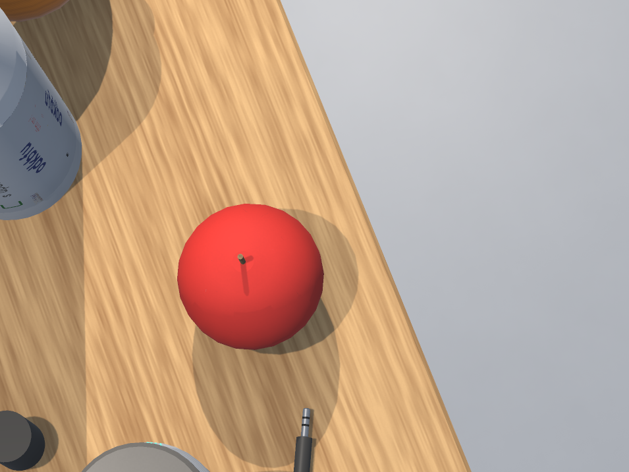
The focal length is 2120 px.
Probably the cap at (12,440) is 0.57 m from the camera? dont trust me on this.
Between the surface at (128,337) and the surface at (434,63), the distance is 0.95 m.
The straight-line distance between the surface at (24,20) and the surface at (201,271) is 0.17 m.
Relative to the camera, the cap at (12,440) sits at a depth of 0.98 m.
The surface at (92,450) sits 1.01 m from the camera.
